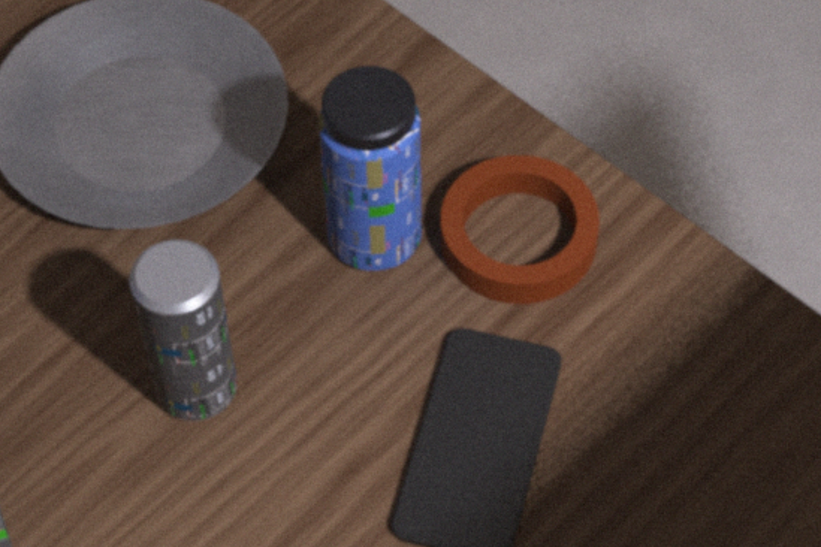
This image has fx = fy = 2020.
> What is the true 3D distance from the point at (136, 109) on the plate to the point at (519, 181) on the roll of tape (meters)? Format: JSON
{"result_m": 0.28}
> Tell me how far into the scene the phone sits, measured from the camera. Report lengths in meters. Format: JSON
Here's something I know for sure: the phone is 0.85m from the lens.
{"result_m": 0.85}
